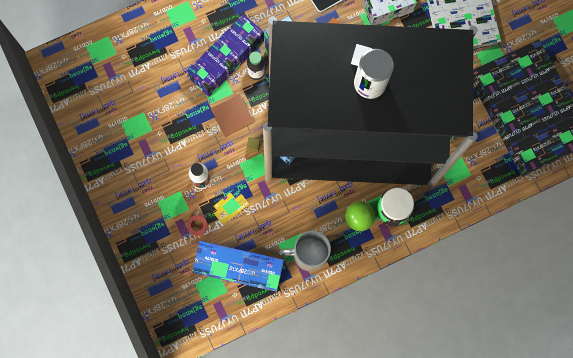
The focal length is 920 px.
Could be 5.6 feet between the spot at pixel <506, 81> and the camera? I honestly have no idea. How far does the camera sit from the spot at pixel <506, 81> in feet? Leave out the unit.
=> 7.7
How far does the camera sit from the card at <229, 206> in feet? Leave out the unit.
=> 7.7
